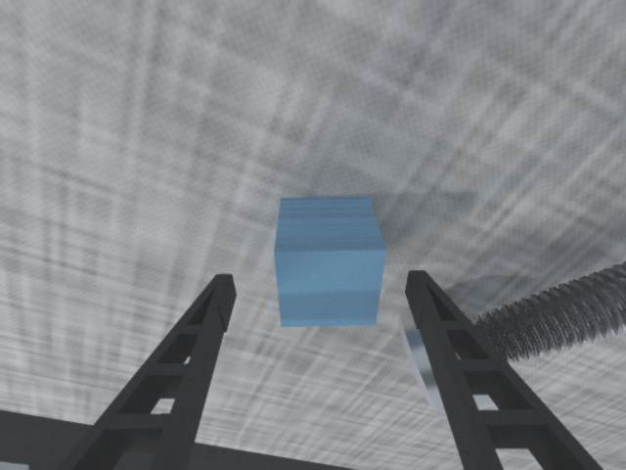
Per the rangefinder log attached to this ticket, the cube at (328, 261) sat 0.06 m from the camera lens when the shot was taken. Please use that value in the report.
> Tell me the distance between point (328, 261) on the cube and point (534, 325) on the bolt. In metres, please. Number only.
0.05
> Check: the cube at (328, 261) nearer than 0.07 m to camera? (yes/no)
Yes.
